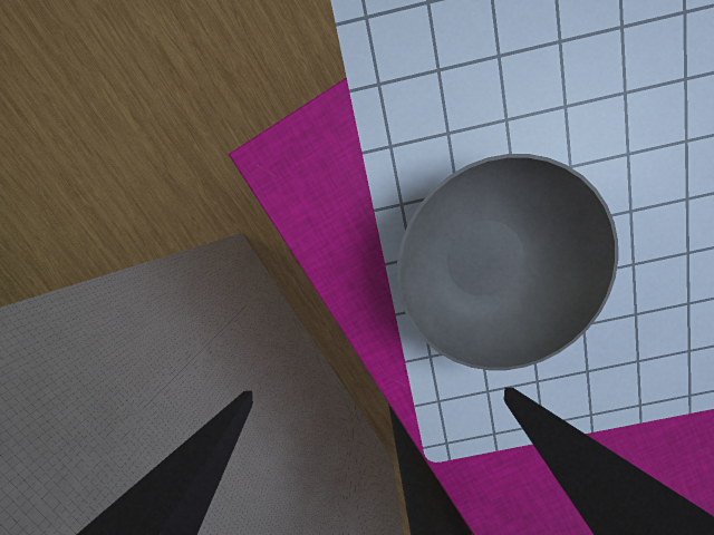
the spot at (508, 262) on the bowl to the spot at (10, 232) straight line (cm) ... 171.1
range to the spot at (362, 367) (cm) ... 136.5
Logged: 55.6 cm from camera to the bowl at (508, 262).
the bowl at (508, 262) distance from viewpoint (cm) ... 55.6
